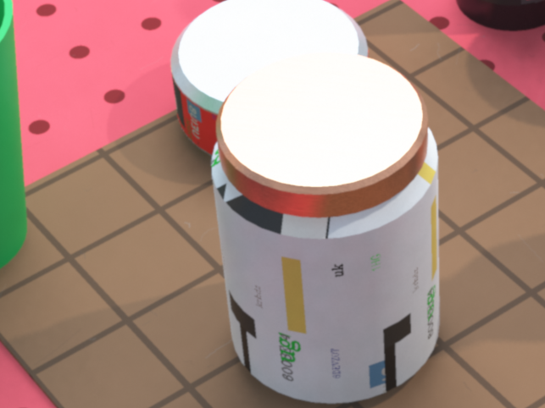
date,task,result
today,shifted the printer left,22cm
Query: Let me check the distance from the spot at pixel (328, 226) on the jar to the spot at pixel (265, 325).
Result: About 6.1cm.
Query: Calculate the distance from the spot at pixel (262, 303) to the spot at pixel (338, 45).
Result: The distance is about 16.9cm.
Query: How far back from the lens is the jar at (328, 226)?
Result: Depth: 66.4cm.
